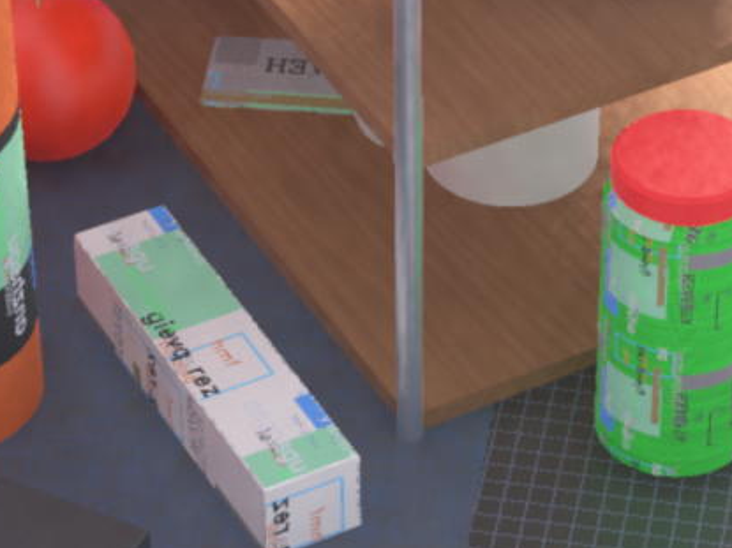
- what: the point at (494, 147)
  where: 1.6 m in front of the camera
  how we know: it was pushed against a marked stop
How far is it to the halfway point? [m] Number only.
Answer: 0.8
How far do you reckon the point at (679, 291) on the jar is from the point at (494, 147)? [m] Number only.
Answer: 0.19
